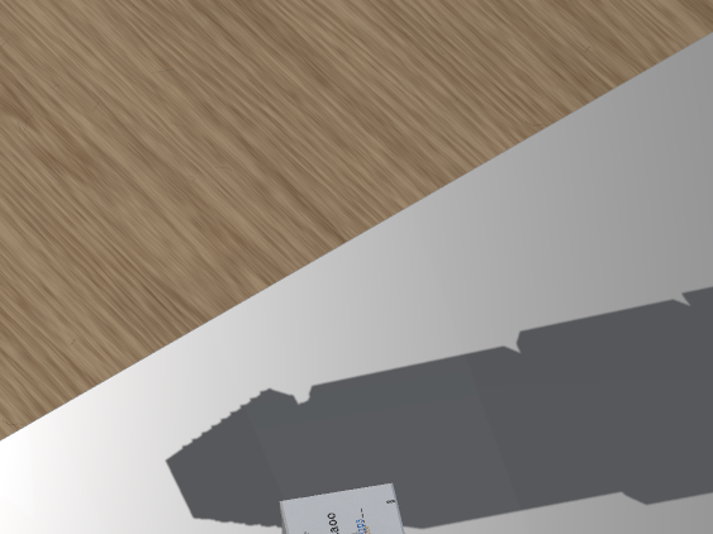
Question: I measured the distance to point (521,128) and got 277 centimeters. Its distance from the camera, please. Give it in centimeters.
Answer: 277 centimeters

